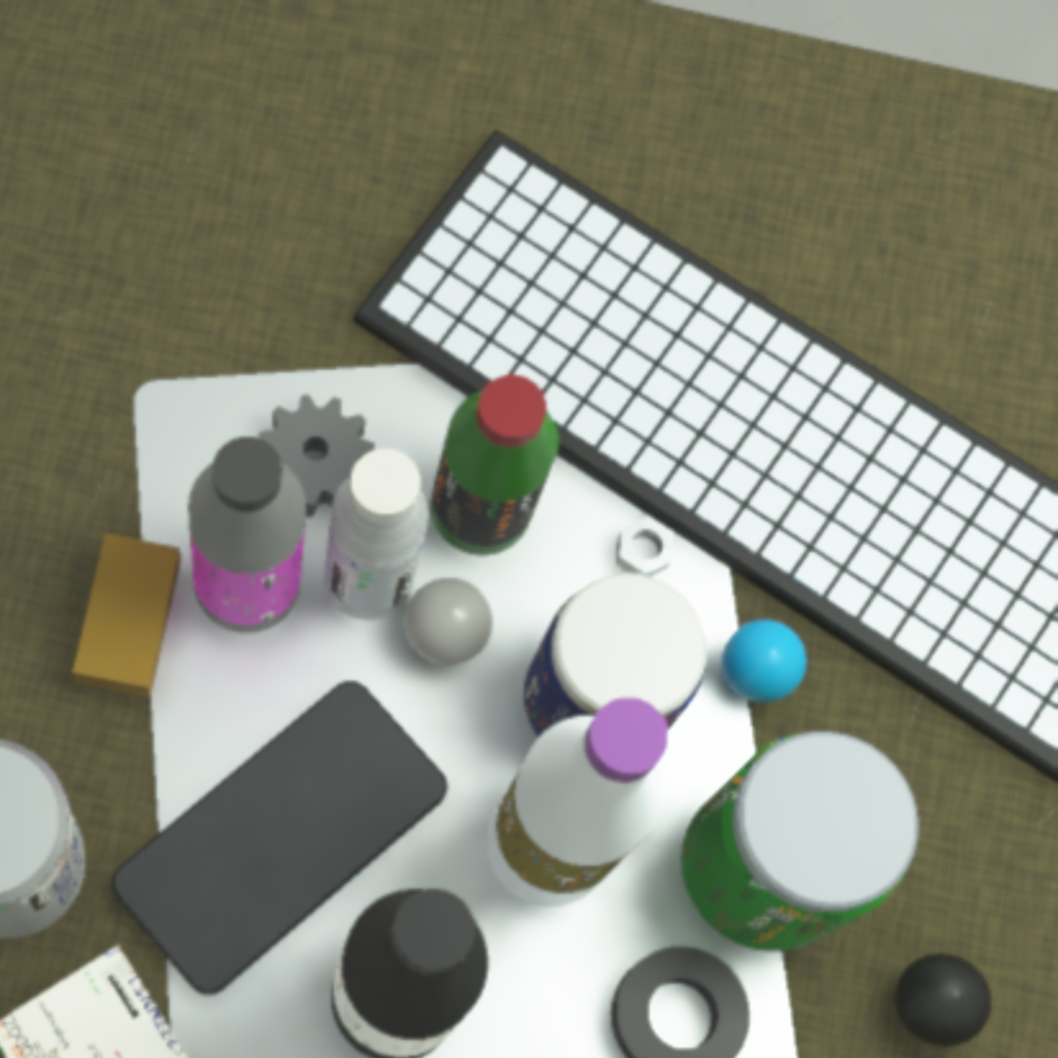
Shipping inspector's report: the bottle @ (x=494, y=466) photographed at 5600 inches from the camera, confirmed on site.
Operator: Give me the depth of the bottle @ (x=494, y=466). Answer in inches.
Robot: About 39.1 inches, going by the photo. Is 5600 inches a typo?
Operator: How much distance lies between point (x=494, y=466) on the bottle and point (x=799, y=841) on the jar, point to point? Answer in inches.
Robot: around 8.4 inches
